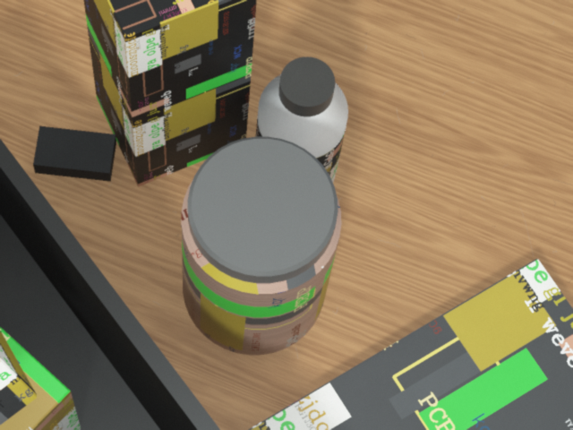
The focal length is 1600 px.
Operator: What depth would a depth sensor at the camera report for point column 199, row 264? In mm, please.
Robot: Roughly 825 mm from the viewpoint.
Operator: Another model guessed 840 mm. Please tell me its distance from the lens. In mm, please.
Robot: Maybe 825 mm.
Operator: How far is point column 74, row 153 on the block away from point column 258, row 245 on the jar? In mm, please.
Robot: ~192 mm
